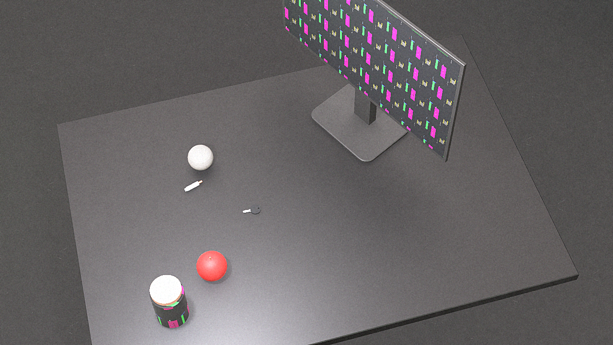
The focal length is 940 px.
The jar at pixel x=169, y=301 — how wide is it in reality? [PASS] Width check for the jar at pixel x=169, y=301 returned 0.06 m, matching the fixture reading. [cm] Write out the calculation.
Physical size: about 6.0 cm, as given
There's nothing to calculate: the width is 6.0 cm.
